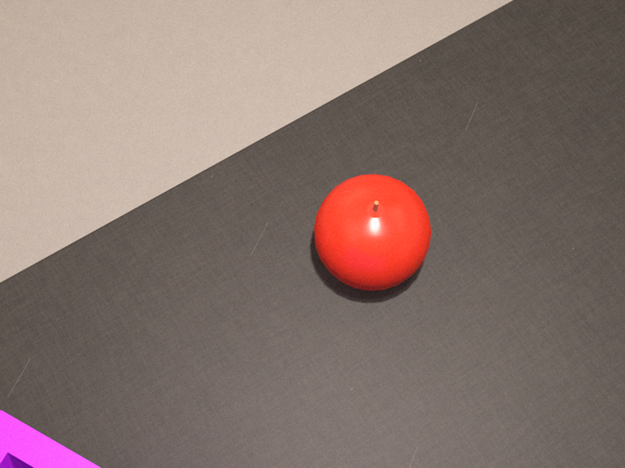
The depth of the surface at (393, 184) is 52.3 cm.
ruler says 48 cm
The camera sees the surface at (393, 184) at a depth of 48 cm.
